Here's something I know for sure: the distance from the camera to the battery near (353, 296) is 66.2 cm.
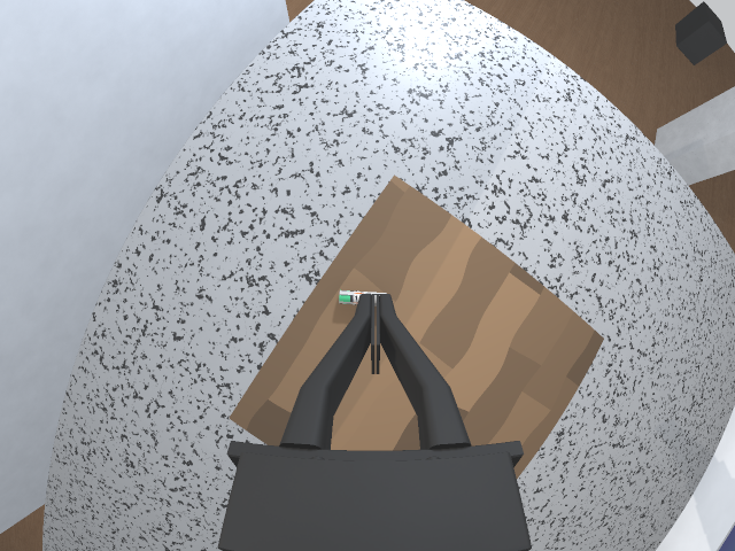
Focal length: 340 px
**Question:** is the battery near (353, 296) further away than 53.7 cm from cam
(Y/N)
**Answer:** Y

